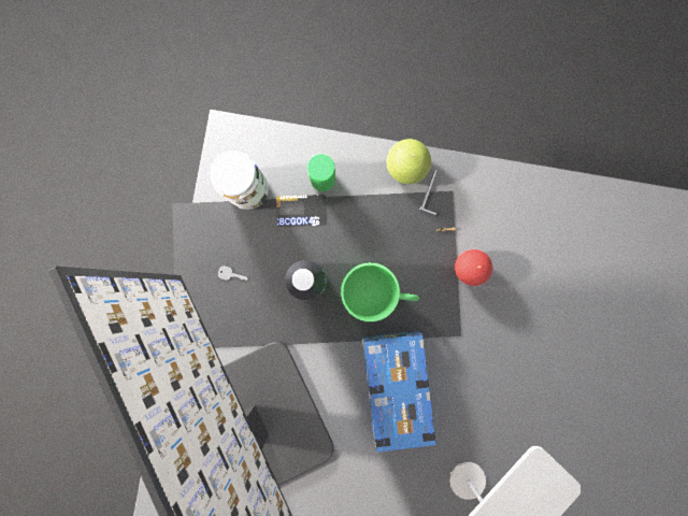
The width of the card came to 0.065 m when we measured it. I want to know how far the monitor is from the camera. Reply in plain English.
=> The camera is 0.719 m from the monitor.
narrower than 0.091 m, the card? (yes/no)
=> yes
